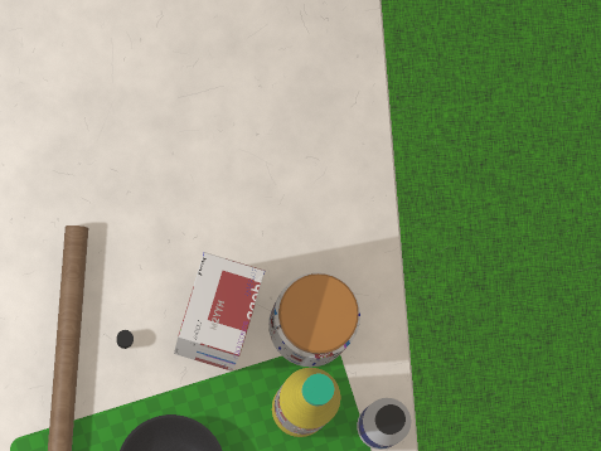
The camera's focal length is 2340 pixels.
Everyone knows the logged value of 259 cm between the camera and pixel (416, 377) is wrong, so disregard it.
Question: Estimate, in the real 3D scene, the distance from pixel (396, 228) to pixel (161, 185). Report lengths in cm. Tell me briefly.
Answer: Measured point to point, pixel (396, 228) and pixel (161, 185) are 26 cm apart.

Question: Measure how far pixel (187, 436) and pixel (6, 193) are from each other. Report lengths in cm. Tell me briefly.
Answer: Measured in 3D, the distance from pixel (187, 436) to pixel (6, 193) is 32 cm.

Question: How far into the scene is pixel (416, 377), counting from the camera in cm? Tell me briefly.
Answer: The distance between the lens and pixel (416, 377) is 314 cm.

